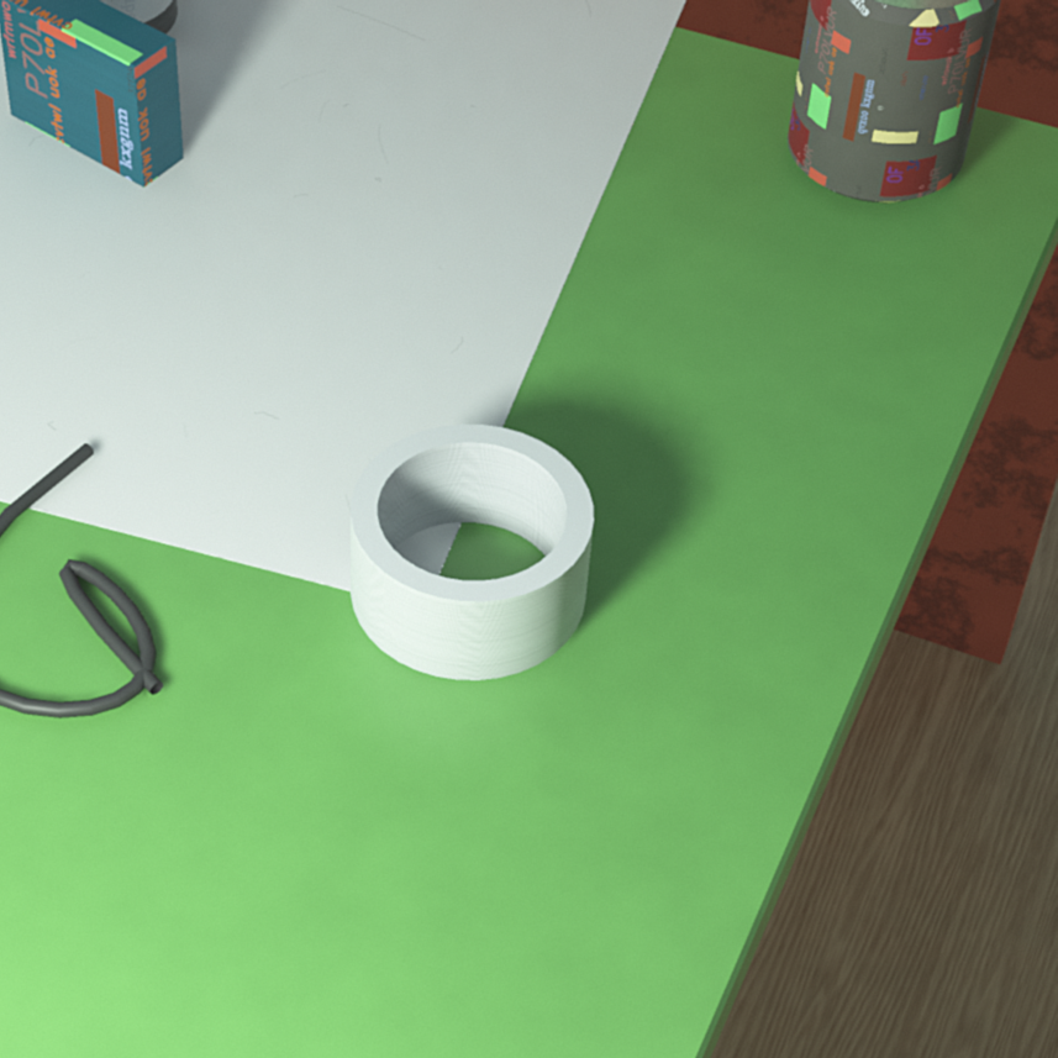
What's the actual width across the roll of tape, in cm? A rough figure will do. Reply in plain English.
Somewhere near 9 cm.

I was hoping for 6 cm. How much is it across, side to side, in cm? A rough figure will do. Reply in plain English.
roughly 9 cm

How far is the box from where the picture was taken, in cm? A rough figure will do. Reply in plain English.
Looks like 118 cm.

